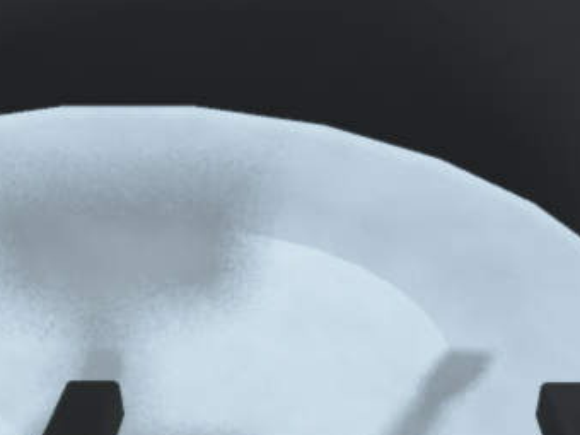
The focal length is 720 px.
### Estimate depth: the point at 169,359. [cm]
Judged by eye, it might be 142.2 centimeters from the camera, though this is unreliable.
Roughly 19.8 cm from the viewpoint.

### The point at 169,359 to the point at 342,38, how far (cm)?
Close to 10.6 cm.

